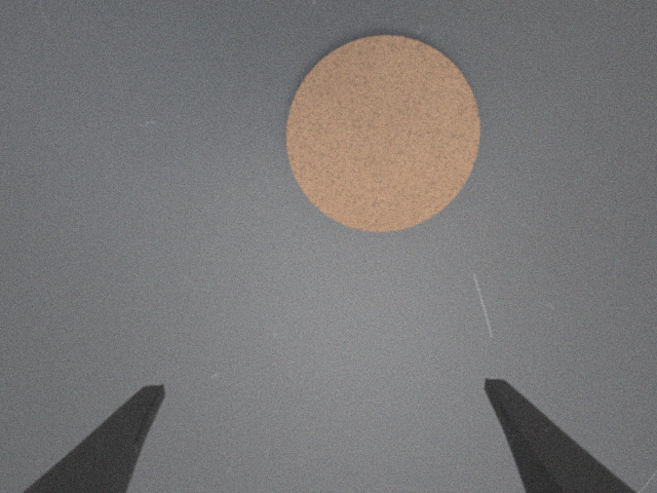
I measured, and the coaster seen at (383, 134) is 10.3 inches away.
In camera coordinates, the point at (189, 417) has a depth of 13.3 inches.
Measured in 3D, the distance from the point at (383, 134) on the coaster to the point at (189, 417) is 8.9 inches.
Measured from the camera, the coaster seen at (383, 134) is 10.3 inches away.
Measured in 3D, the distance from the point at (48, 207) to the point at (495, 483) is 13.9 inches.
